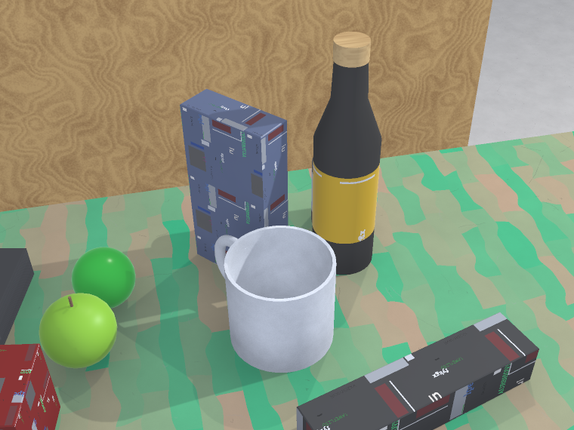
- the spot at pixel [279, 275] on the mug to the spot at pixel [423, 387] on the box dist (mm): 175
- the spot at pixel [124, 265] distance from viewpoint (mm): 658
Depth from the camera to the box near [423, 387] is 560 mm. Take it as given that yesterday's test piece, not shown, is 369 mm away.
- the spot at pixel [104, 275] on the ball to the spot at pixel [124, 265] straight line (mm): 22
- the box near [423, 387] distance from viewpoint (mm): 560
